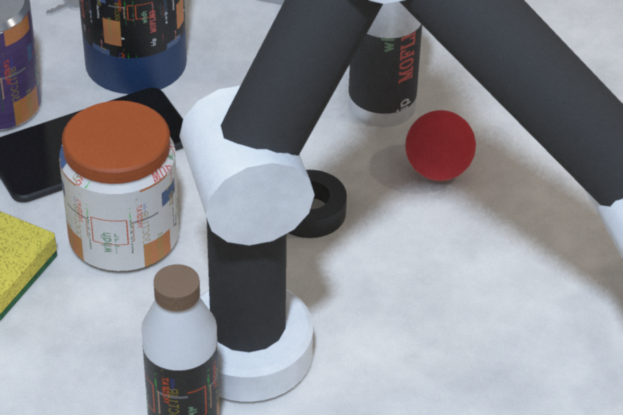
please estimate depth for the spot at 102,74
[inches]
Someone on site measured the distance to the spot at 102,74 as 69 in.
69 in

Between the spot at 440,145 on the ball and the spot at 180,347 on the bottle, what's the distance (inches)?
15 in

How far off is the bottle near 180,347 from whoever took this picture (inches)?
53 in

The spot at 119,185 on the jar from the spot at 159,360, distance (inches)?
8 in

